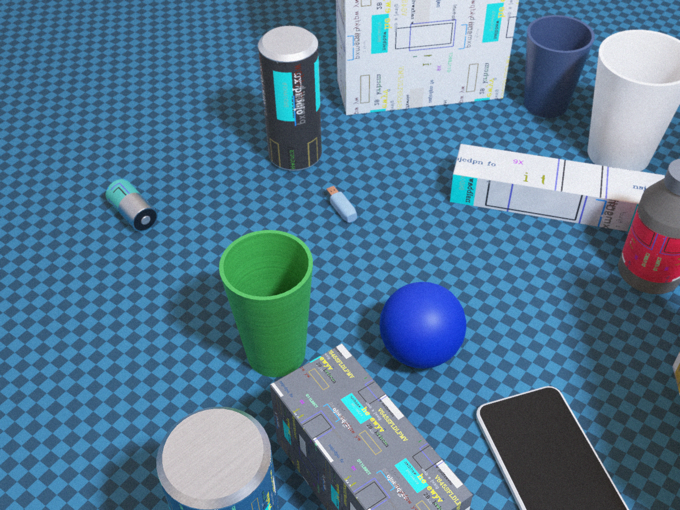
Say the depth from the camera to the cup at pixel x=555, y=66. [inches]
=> 32.3in
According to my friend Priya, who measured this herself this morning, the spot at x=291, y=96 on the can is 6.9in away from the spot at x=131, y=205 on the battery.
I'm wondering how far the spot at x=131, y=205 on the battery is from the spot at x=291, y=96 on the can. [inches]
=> 6.9in
